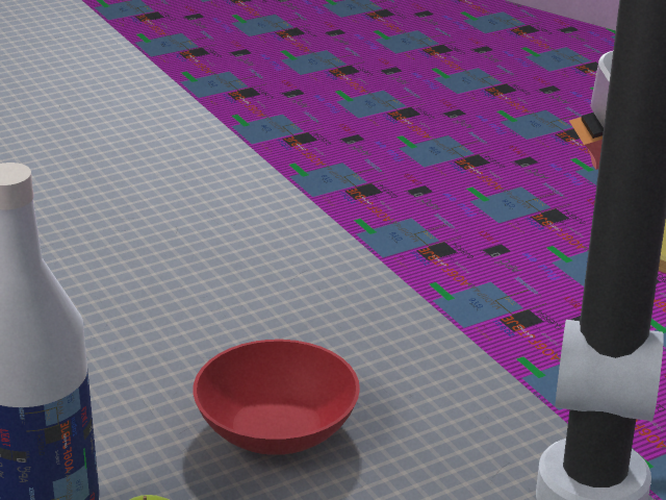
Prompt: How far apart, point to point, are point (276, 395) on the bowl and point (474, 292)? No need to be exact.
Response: 159 cm

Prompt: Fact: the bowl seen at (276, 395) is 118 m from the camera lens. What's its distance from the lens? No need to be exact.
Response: I think there's been a mix-up: it looks like 118 cm, not 118 m.

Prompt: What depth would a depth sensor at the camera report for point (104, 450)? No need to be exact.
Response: 112 cm

